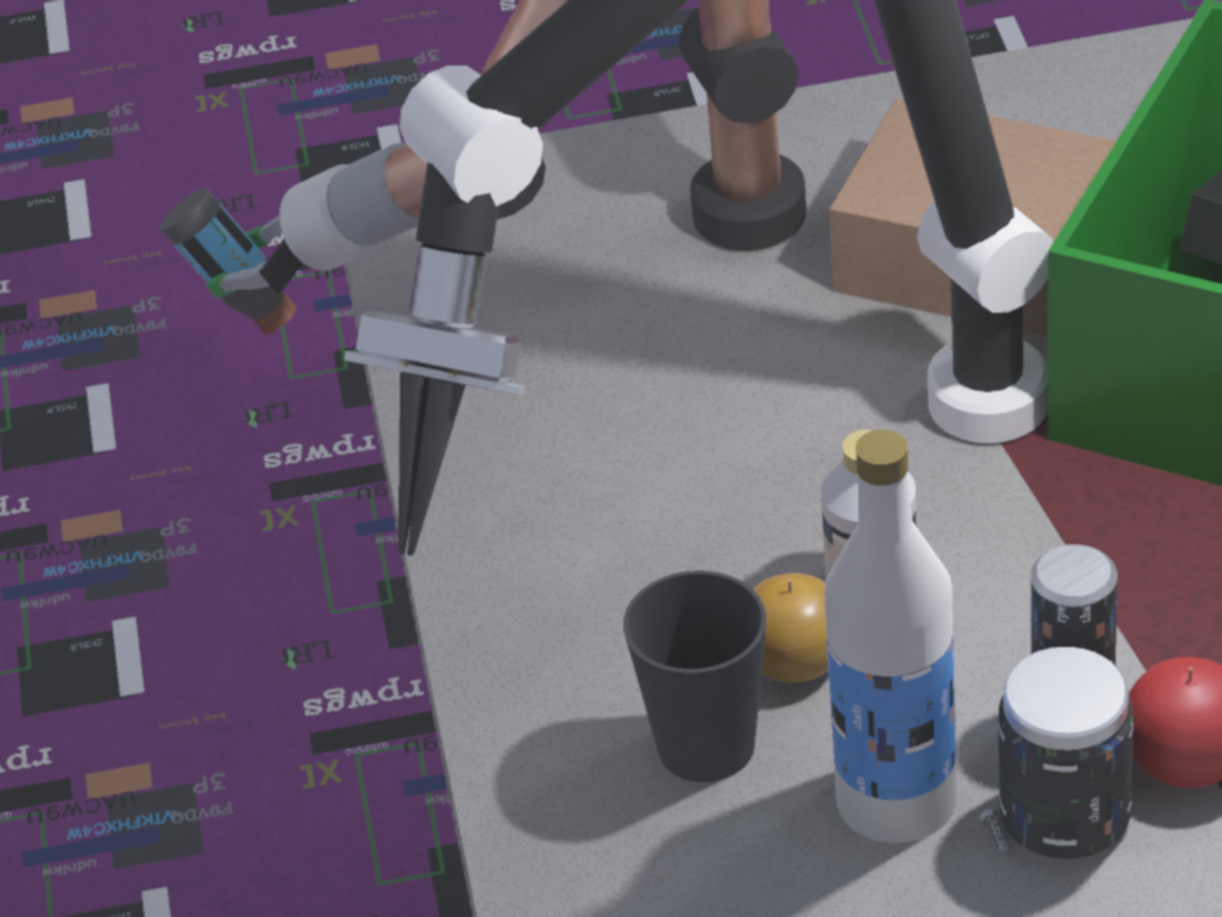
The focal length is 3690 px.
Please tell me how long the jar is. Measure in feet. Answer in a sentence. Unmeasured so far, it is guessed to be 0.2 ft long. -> It comes to about 0.4 ft.
